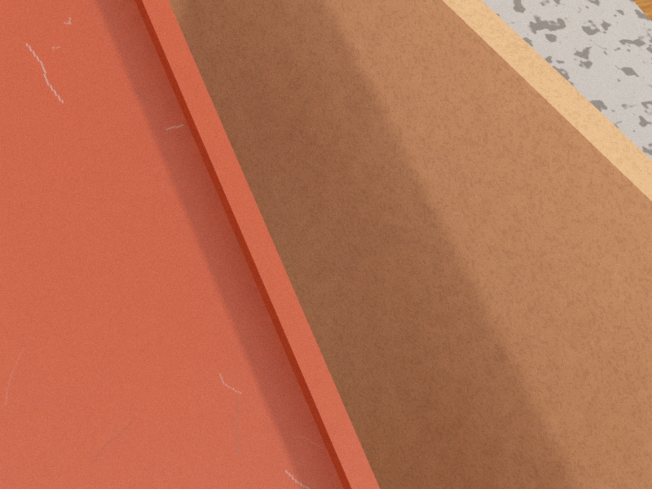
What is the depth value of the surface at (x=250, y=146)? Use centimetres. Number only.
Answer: 28.4
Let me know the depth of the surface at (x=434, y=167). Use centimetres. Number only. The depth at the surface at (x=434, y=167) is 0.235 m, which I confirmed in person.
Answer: 23.5
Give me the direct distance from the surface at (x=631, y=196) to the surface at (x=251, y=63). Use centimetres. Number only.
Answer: 10
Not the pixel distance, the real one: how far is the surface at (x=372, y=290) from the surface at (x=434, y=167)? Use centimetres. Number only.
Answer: 4
